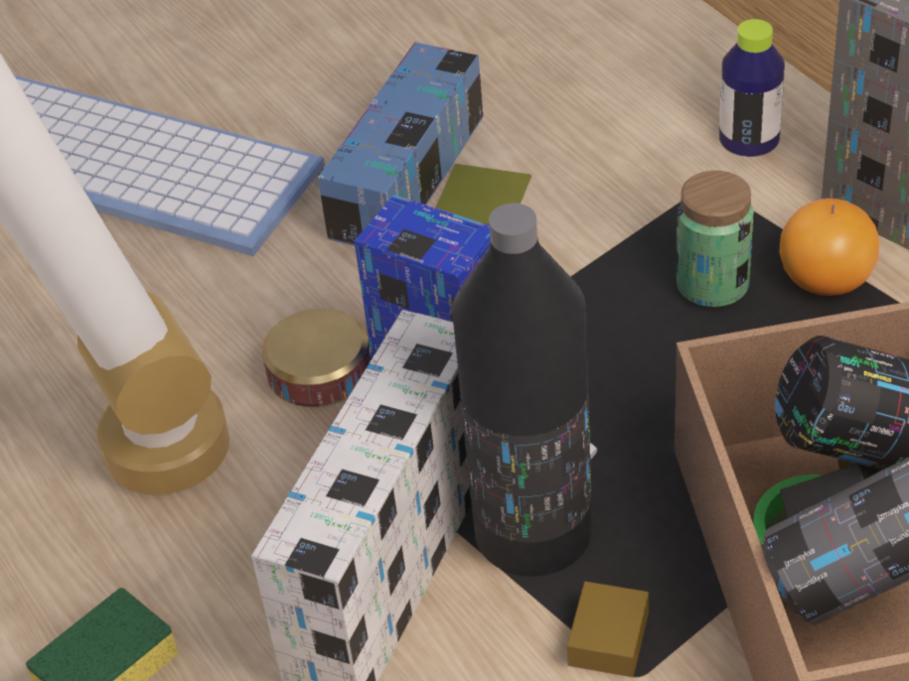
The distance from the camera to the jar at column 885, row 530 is 117 centimeters.
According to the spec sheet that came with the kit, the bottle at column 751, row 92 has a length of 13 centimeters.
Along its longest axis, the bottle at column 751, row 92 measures 13 centimeters.
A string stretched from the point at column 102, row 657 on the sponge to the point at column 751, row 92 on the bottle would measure 76 centimeters.
